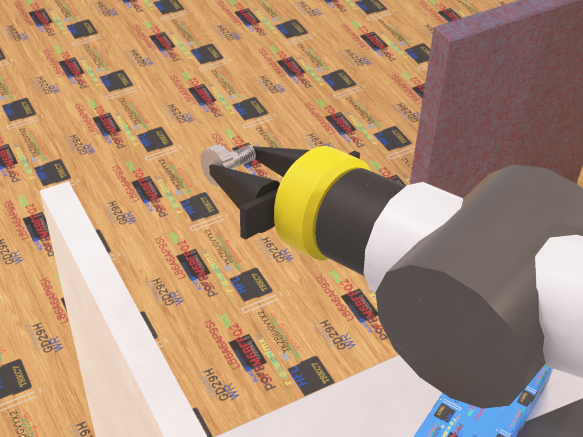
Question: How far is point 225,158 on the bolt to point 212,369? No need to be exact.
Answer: approx 147 centimeters

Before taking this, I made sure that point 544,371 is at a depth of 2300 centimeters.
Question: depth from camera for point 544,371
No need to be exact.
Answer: Roughly 94 centimeters. The 2300 centimeters figure must have the wrong number or unit.

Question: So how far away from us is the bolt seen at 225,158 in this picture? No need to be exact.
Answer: Maybe 67 centimeters.

